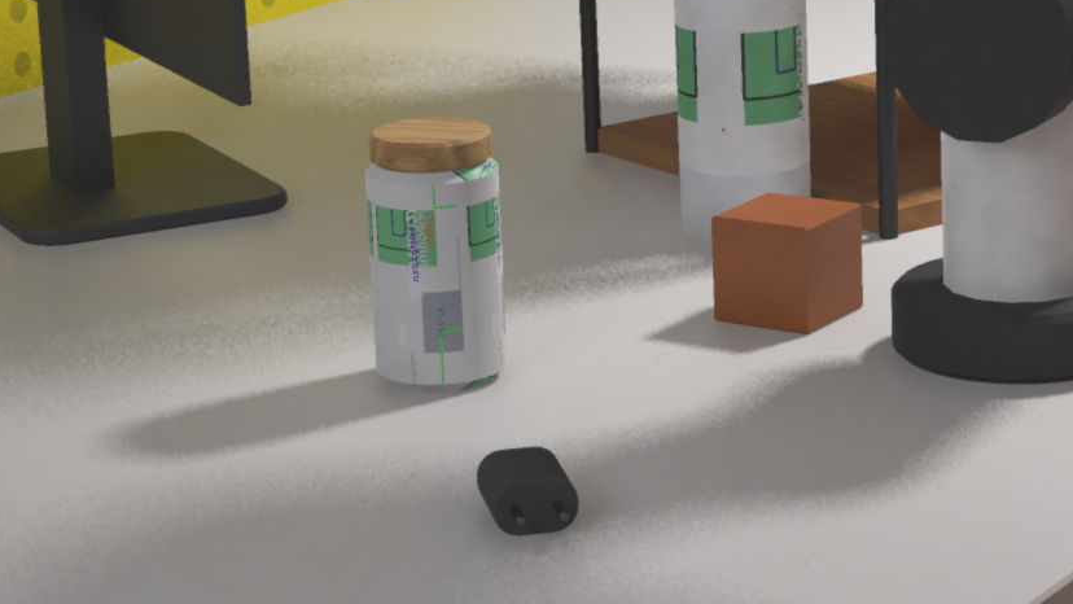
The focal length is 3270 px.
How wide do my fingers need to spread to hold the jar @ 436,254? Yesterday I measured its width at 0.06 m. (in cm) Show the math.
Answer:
Actual size ≈ 6.0 cm, as given
No estimate is needed, so the answer is 6.0 cm.
